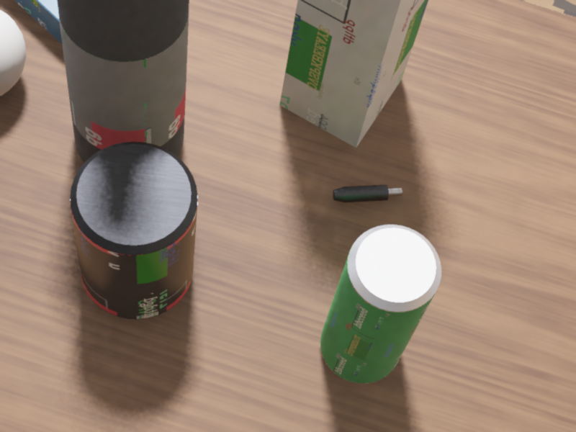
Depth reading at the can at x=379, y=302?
65.3 centimeters
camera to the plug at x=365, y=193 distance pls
82 centimeters
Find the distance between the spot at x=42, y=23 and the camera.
86.1 centimeters
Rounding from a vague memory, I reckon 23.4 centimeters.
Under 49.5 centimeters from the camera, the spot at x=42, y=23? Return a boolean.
false
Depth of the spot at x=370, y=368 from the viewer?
73.9 centimeters
